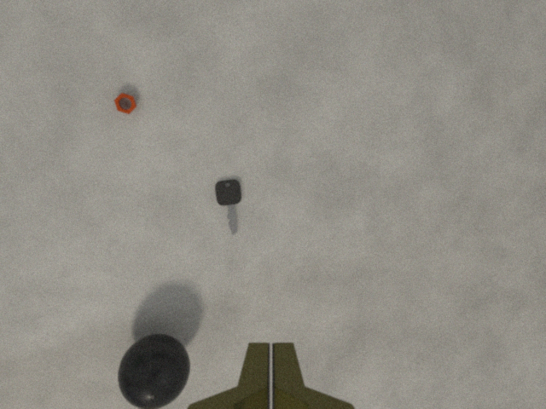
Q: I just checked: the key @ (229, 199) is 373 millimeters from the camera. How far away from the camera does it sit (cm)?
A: In camera coordinates, the key @ (229, 199) has a depth of 37.3 centimetres.
